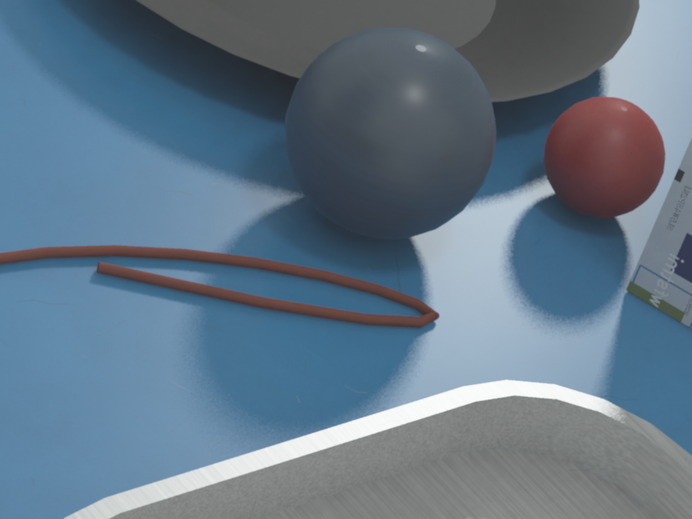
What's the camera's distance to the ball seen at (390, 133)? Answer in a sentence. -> The depth of the ball seen at (390, 133) is 102.8cm.
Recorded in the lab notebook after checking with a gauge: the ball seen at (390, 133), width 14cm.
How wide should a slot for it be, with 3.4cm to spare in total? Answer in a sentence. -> It works out to 17.4cm.
